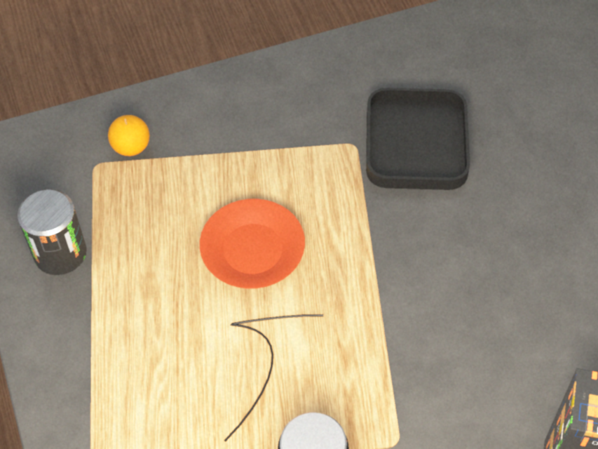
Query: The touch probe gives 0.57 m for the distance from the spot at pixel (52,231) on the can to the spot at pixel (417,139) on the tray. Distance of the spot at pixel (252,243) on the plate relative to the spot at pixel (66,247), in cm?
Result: 26 centimetres
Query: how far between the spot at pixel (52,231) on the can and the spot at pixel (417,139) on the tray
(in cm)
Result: 57 centimetres
